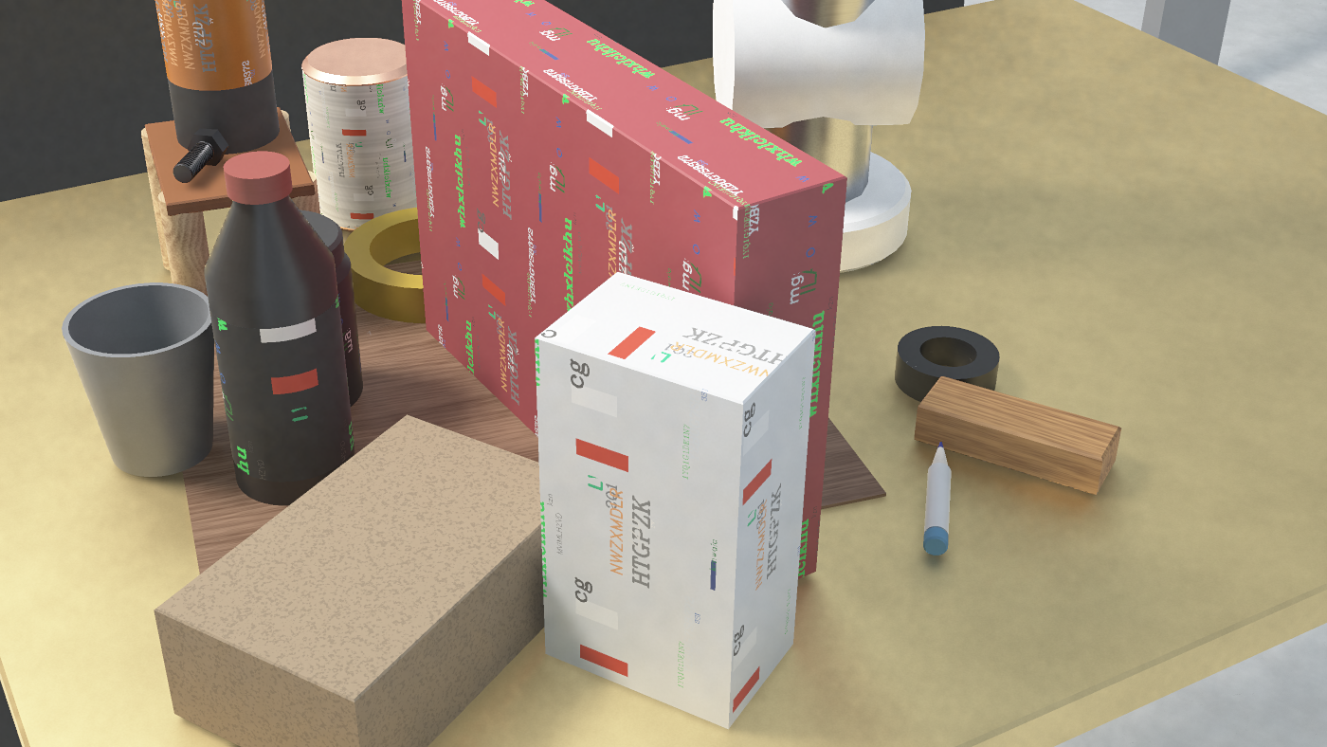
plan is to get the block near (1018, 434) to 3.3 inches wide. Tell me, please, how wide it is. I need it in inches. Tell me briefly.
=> The block near (1018, 434) measures 1.5 inches across.
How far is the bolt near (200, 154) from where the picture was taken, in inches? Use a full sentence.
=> The range from the camera to the bolt near (200, 154) is 36.8 inches.
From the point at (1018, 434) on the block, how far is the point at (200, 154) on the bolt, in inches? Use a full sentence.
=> Measured point to point, the point at (1018, 434) on the block and the point at (200, 154) on the bolt are 18.9 inches apart.
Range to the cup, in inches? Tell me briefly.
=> The cup is at a depth of 32.1 inches.
